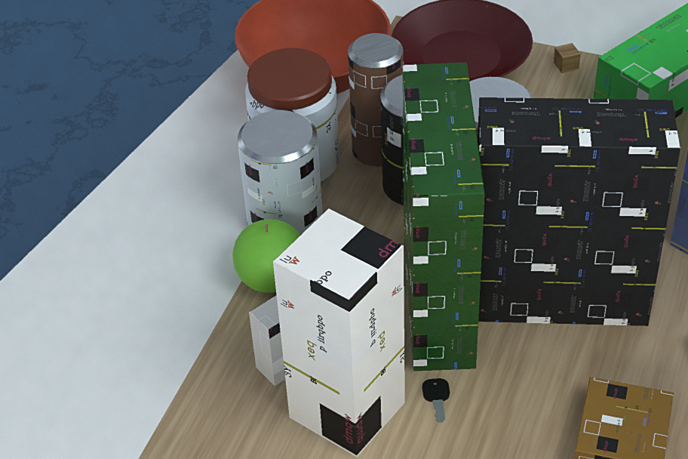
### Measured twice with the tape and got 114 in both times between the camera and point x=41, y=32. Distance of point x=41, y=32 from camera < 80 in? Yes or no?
no

